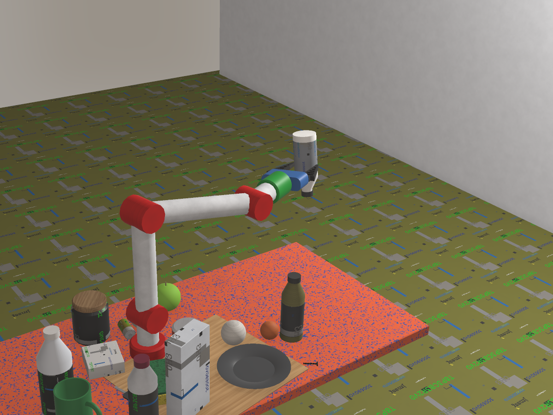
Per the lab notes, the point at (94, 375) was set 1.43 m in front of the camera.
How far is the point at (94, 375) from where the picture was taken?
1.43 m
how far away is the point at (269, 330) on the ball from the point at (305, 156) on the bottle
0.38 m
